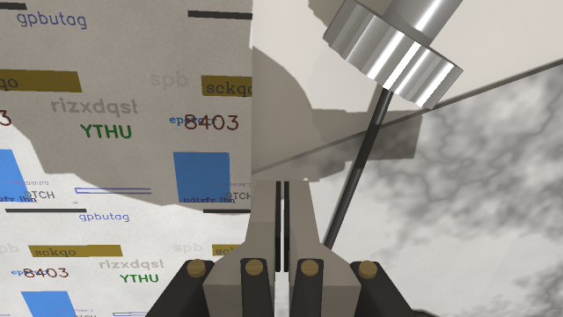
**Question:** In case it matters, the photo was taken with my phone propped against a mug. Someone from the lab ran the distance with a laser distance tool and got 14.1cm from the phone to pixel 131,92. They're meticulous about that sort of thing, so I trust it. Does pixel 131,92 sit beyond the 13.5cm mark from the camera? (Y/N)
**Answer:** Y.

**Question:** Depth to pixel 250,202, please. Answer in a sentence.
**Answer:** The depth is 17.3cm.

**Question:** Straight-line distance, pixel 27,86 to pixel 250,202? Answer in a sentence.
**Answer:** It comes to 9.9cm.

